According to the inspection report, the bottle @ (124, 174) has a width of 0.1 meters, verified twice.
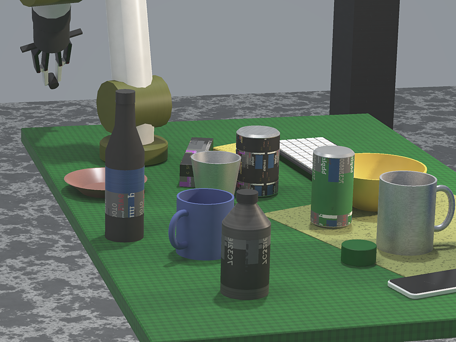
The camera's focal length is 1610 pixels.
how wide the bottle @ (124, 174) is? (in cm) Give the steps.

Real span = 10.0 cm (your figure)
There's nothing to calculate: the width is 10.0 cm.
